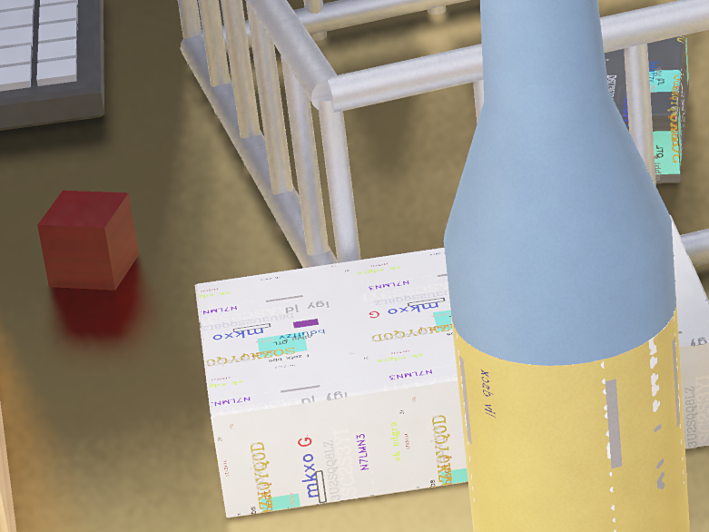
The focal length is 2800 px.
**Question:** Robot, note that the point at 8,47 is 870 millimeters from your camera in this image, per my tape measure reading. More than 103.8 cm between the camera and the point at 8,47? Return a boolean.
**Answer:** False

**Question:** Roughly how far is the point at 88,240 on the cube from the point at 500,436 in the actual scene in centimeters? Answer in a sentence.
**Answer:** The straight-line distance between the point at 88,240 on the cube and the point at 500,436 is 22.5 cm.

